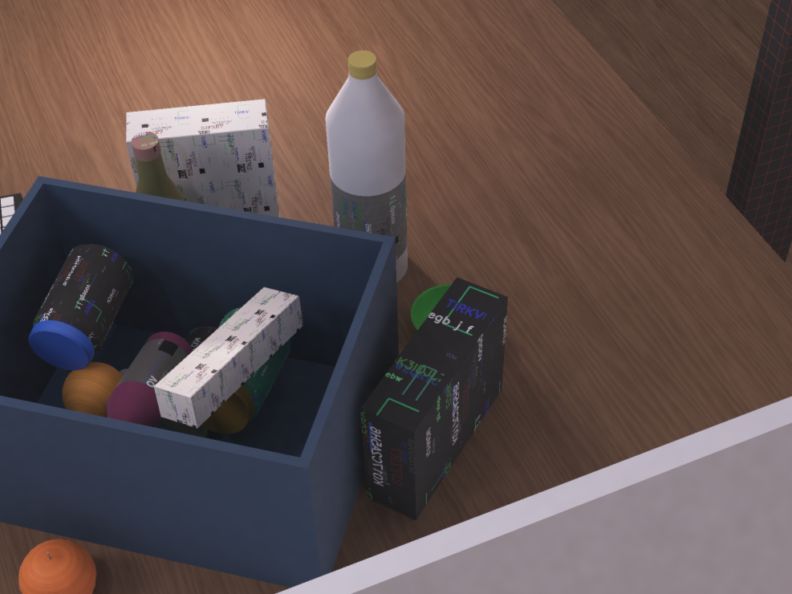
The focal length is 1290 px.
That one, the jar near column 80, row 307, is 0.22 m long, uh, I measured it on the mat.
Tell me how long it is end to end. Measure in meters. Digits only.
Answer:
0.22
